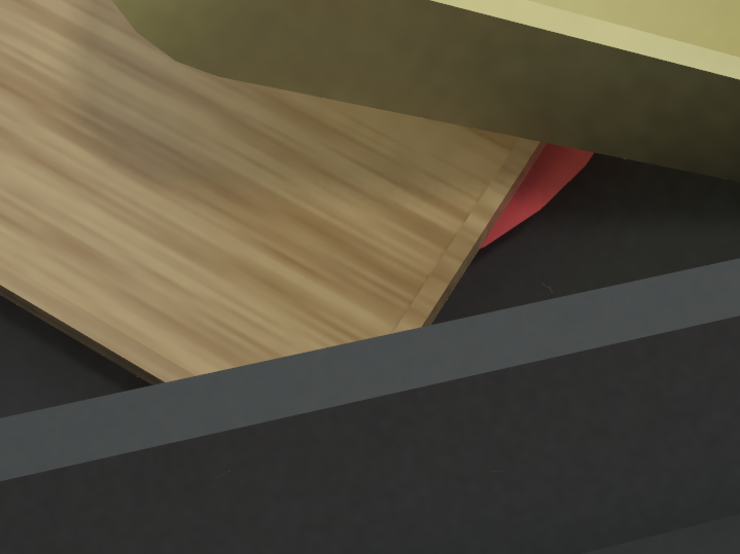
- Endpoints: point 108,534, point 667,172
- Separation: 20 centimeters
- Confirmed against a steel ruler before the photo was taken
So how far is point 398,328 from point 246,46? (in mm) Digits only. 83
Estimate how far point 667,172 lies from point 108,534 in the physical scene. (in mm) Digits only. 200
